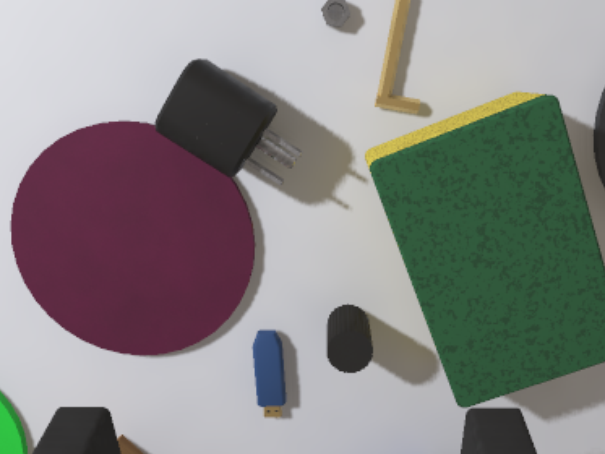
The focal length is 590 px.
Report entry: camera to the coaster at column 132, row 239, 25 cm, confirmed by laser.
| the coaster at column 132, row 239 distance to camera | 25 cm |
